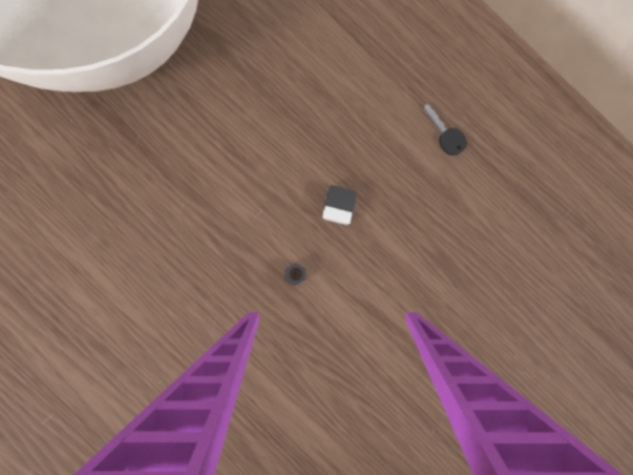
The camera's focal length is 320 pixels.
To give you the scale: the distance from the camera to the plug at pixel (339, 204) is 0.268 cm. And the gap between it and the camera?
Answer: That 0.268 cm doesn't fit this picture. I'd estimate 0.268 m.
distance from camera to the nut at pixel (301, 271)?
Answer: 0.258 m.
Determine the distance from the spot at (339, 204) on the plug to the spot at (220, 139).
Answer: 0.116 m.
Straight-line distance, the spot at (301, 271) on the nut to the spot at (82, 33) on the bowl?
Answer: 0.27 m.
